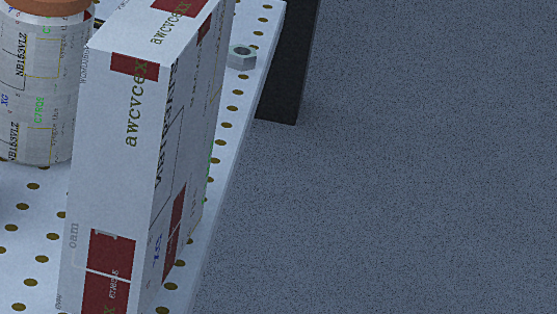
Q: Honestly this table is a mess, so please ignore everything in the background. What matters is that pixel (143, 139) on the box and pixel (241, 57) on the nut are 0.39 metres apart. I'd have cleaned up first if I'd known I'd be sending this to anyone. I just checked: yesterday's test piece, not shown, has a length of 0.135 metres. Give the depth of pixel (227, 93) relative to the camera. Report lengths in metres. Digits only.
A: 1.294
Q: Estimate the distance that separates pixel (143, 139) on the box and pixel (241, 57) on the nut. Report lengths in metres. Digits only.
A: 0.39
